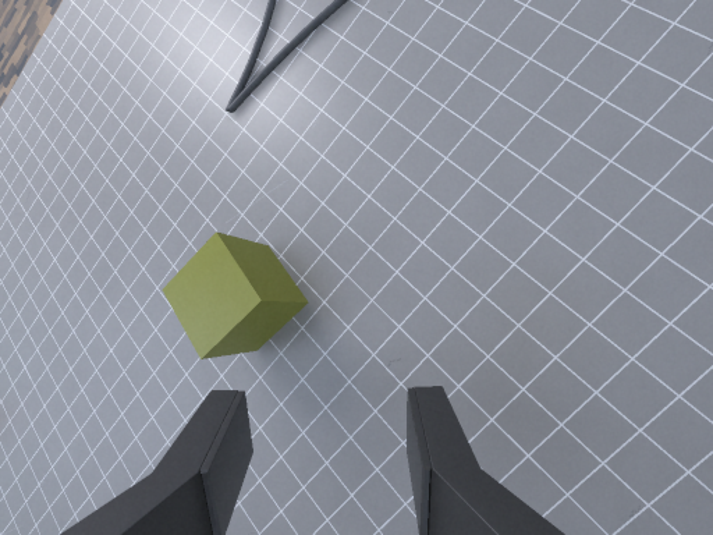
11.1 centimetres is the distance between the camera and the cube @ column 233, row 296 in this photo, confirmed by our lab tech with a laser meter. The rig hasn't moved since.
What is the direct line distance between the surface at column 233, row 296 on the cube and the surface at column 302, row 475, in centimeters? 6.4 centimetres
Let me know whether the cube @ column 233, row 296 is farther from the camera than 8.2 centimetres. yes
